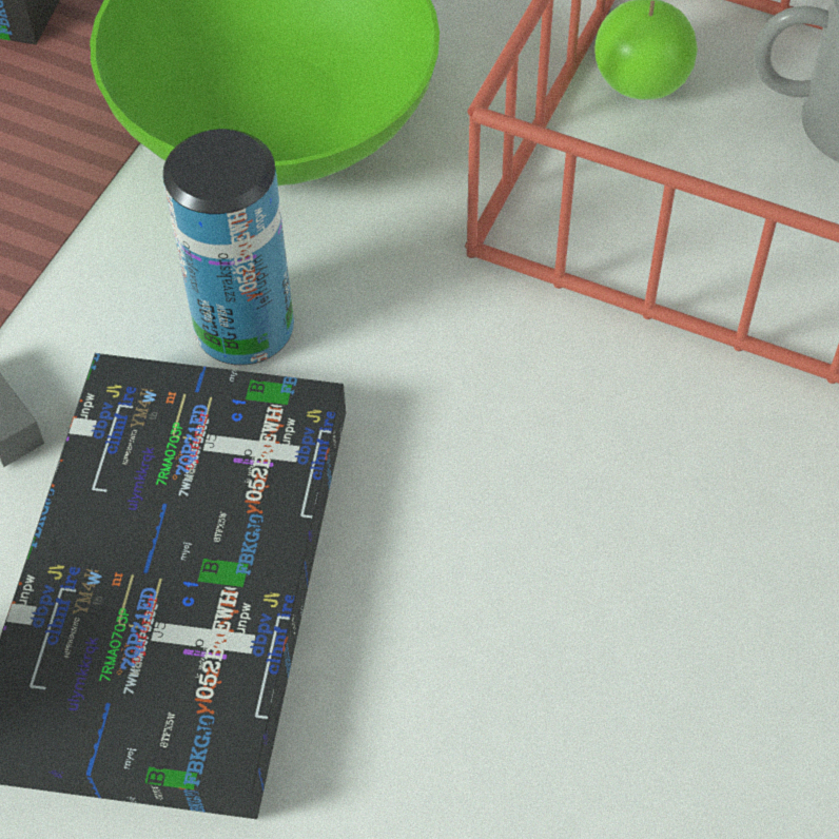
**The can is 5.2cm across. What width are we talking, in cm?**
5.2cm

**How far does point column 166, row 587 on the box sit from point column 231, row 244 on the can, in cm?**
I get 16.5cm.

